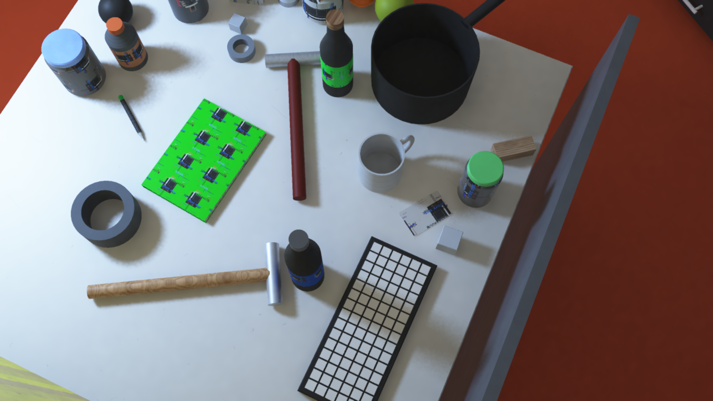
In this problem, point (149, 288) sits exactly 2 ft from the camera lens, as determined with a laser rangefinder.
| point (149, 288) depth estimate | 2 ft |
